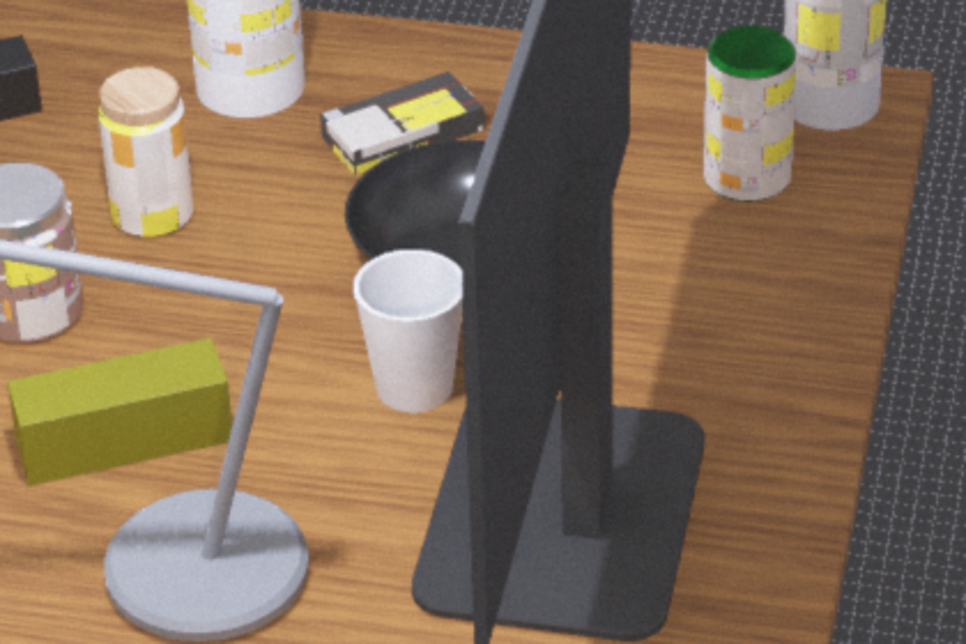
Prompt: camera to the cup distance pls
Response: About 7.2 ft

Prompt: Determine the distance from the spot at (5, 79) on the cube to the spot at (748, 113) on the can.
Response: About 1.9 ft

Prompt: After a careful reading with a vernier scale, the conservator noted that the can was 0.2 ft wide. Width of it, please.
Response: 0.2 ft

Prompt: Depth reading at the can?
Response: About 7.5 ft

